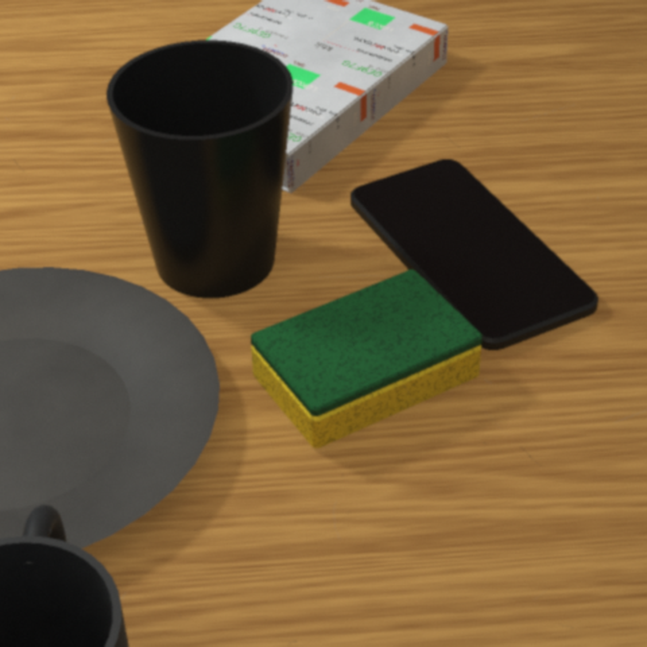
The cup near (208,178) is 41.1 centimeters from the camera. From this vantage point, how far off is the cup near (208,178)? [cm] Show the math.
Distance = 41.1 cm (your figure)
No estimate is needed, so the answer is 41.1 cm.
